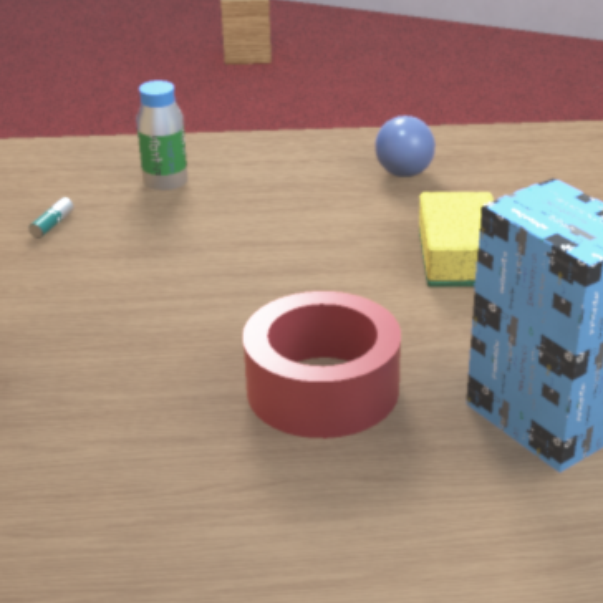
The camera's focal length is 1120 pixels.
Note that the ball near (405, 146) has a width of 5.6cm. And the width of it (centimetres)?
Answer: The ball near (405, 146) measures 5.6 cm across.
